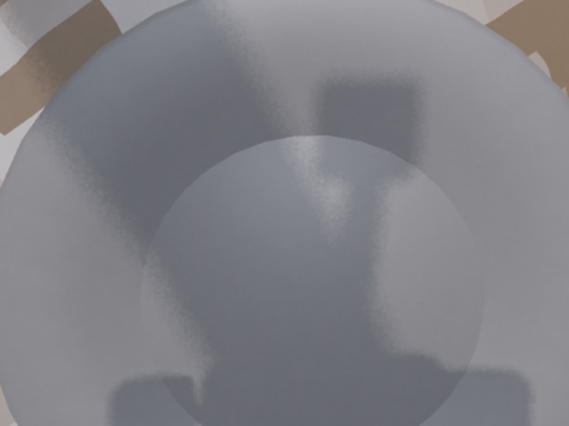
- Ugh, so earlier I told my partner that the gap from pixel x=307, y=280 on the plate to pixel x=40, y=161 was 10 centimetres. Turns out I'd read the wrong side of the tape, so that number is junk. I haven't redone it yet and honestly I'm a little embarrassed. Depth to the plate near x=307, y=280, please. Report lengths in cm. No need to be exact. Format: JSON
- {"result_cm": 24}
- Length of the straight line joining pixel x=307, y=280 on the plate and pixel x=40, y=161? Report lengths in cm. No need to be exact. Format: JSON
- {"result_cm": 11}
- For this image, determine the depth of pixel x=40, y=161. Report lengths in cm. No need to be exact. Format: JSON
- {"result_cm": 22}
